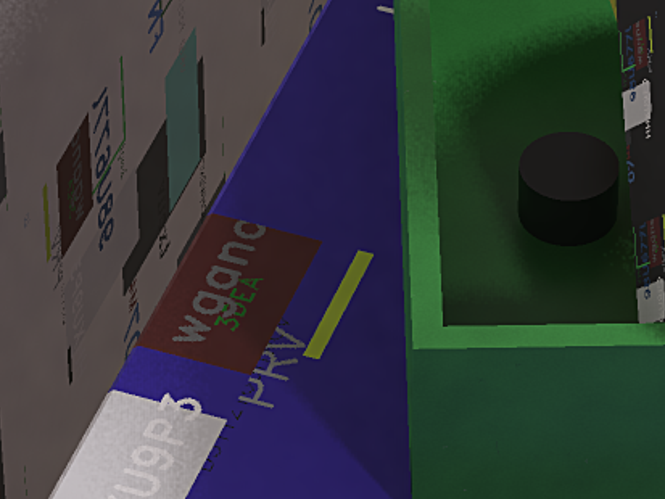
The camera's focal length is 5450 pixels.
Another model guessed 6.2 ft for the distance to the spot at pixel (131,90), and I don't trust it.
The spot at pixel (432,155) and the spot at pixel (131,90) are 2.7 ft apart.
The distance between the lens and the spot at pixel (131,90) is 8.1 ft.
